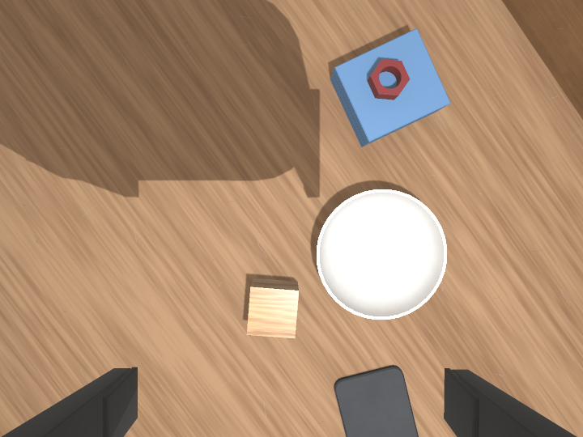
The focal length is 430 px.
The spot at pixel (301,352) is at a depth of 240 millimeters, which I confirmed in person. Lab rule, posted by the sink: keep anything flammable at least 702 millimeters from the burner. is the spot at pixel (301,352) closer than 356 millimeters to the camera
Yes.
